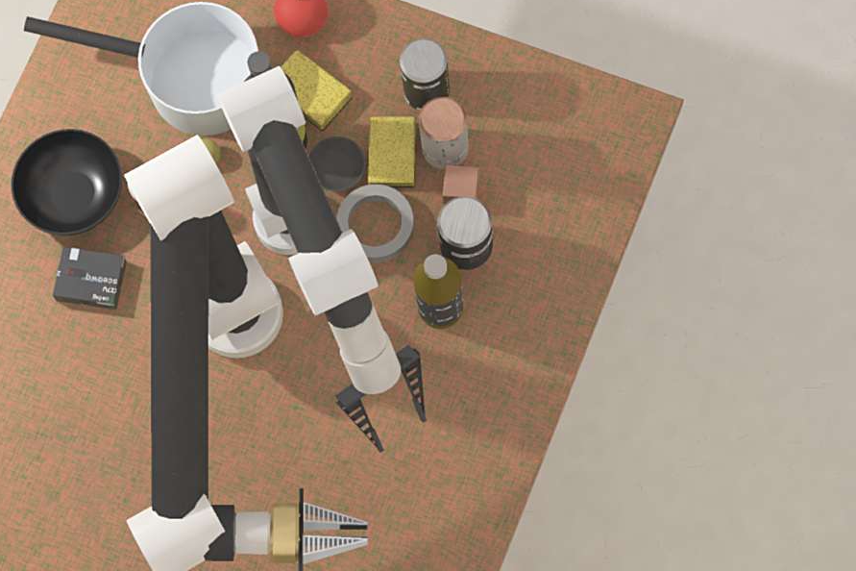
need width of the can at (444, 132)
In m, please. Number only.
0.06

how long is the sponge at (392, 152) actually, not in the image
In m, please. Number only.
0.1

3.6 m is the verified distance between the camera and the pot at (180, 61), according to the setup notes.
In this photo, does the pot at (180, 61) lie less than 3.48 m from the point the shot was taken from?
Nope

